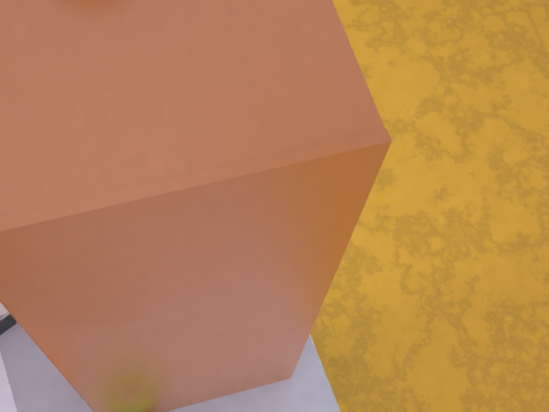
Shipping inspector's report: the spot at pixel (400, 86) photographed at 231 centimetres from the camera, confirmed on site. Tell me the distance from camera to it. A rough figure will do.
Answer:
Depth: 231 centimetres.
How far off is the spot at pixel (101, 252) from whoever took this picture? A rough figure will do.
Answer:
50 centimetres from the camera.
